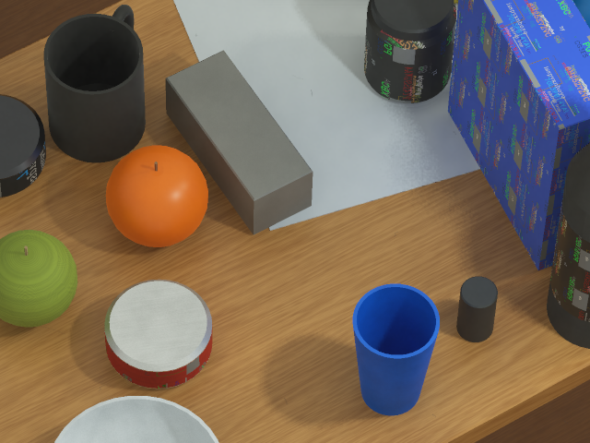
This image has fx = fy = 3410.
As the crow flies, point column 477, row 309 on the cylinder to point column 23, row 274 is 36 centimeters.
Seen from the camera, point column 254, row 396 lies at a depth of 270 centimeters.
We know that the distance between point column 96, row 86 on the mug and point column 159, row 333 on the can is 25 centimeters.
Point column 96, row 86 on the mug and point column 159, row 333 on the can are 25 centimeters apart.
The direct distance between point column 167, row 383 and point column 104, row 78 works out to 28 centimeters.
